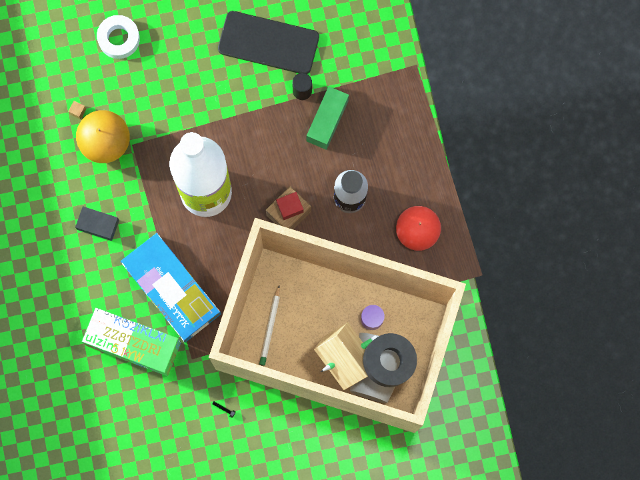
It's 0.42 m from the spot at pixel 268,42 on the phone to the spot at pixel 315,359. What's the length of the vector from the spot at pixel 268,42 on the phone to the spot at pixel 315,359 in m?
0.42

